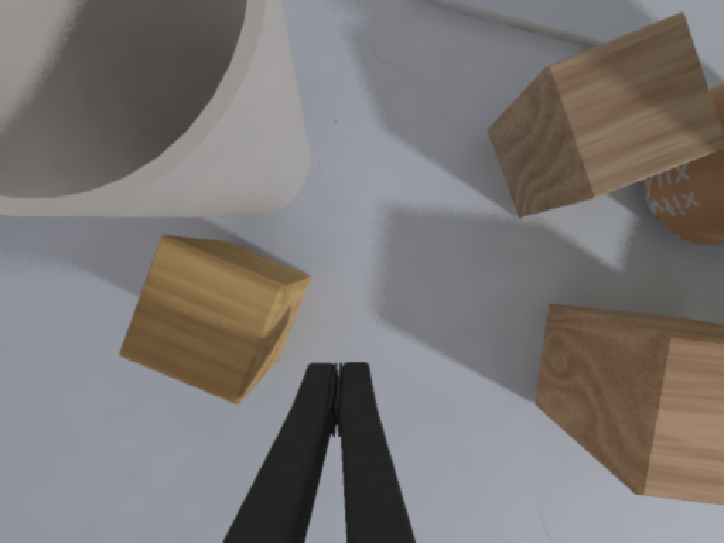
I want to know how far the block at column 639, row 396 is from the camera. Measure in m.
0.082
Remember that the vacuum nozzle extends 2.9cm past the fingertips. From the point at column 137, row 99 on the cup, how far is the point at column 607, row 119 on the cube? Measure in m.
0.154
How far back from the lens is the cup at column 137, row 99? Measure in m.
0.097
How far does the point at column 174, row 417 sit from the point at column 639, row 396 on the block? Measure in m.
0.186
